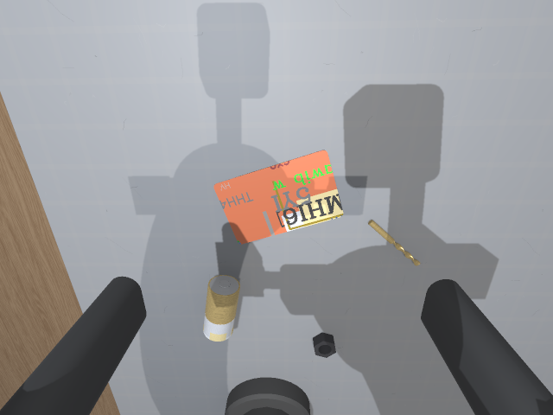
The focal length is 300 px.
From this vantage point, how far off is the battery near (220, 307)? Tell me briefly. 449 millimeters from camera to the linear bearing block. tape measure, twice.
Approximately 235 millimeters.

